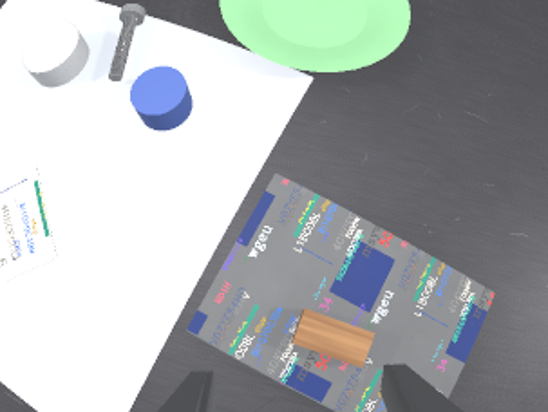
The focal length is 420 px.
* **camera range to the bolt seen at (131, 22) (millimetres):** 327
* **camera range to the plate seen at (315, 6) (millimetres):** 344
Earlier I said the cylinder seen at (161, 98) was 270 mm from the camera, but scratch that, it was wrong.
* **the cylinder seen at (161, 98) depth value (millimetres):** 292
